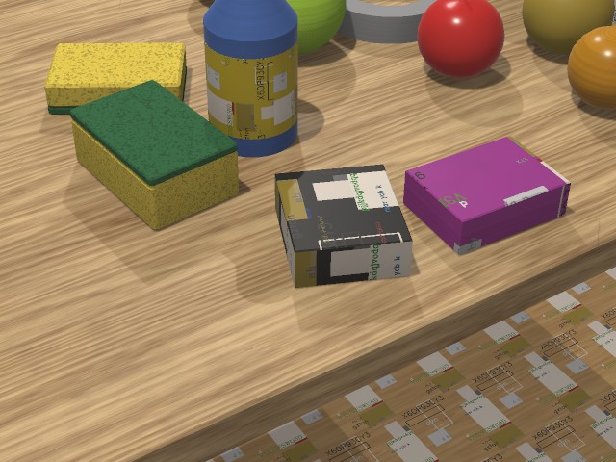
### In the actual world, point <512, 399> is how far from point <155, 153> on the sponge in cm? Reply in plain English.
130 cm or so.

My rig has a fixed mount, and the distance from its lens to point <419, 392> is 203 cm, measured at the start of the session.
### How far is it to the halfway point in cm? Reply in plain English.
It works out to 101.5 cm.

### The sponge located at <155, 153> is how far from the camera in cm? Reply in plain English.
That's 75.9 cm.

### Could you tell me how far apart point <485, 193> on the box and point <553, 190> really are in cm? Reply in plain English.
It comes to 4.8 cm.

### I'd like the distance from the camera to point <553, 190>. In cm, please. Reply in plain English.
75.8 cm.

